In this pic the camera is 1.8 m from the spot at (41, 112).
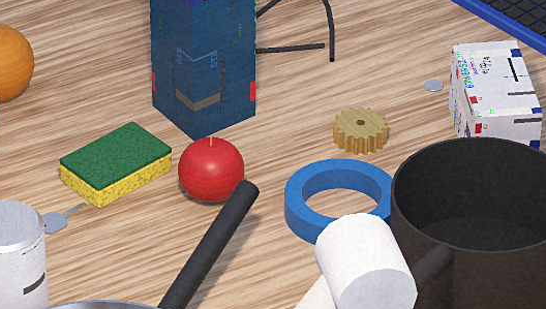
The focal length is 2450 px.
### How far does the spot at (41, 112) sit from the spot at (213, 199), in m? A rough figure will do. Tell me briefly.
It comes to 0.2 m.

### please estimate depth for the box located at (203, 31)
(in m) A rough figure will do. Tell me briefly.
1.7 m from the camera.

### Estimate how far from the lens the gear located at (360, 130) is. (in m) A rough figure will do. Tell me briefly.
It's 1.8 m away.

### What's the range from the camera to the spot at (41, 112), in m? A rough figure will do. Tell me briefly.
1.8 m.

